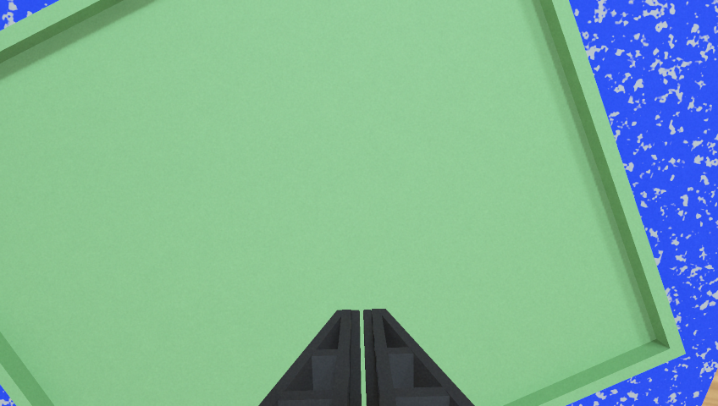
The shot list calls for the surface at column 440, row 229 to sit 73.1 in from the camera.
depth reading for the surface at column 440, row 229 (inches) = 7.9
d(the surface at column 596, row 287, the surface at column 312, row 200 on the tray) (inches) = 5.7
